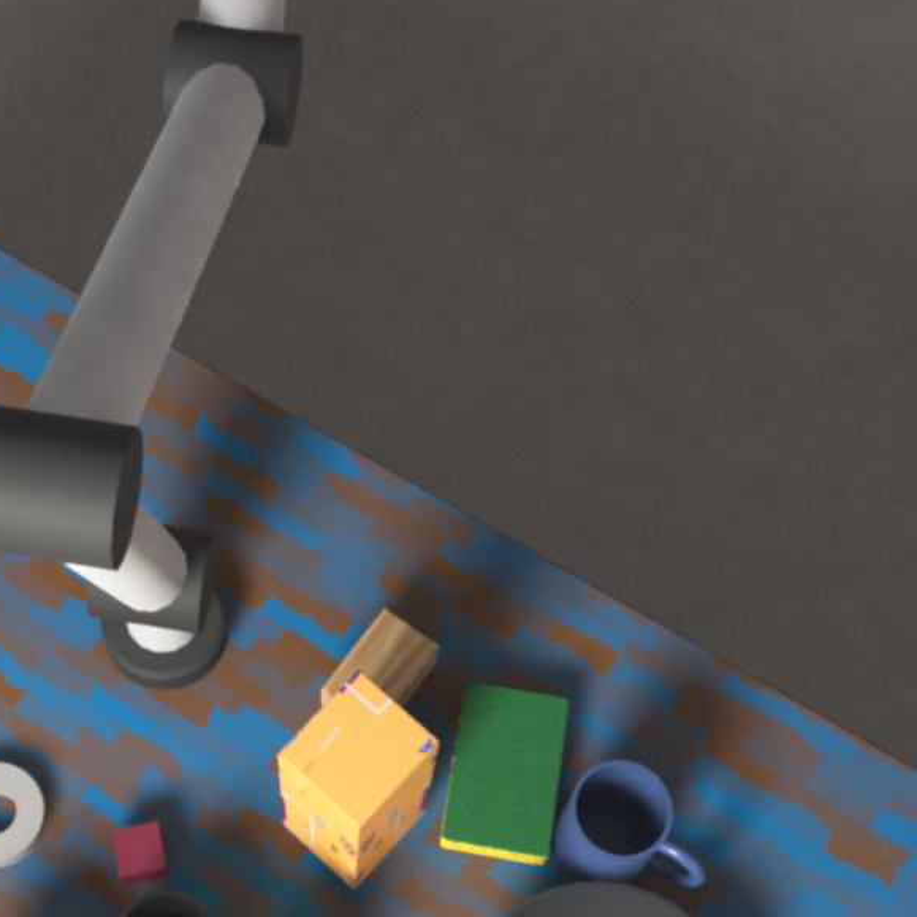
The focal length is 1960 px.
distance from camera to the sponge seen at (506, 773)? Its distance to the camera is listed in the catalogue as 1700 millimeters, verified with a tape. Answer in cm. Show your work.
Depth = 170.0 cm (from the question)
So the depth is 170.0 cm.
